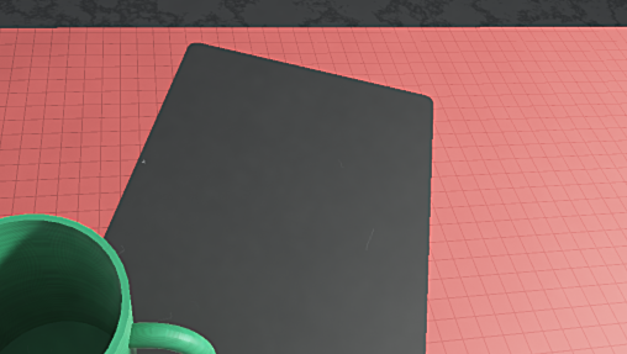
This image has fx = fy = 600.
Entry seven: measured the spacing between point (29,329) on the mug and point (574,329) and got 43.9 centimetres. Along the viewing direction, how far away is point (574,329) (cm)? About 53.2 centimetres
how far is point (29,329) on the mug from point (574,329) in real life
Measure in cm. 43.9 centimetres
